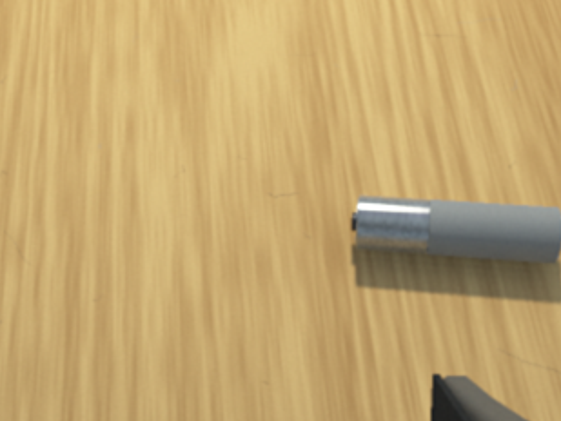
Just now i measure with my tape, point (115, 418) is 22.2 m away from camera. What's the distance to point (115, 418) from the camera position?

It looks closer to 22.2 centimetres, so I'd double-check that 22.2 m.

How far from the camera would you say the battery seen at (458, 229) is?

23.1 centimetres.

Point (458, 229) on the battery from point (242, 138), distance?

7 centimetres.

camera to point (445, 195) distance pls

25.2 centimetres.

